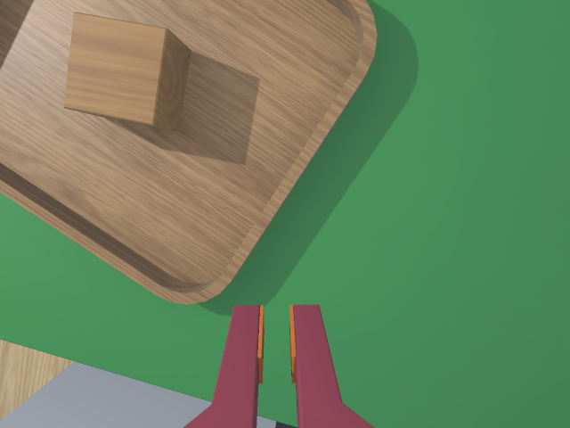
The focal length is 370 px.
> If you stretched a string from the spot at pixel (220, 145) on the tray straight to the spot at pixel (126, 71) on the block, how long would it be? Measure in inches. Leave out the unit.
2.9
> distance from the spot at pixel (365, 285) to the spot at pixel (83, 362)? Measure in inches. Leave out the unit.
9
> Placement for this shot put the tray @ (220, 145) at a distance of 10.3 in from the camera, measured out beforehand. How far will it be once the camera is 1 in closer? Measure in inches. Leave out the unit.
9.3
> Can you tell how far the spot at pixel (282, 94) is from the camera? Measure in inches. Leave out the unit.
10
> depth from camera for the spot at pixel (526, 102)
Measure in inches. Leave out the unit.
9.6
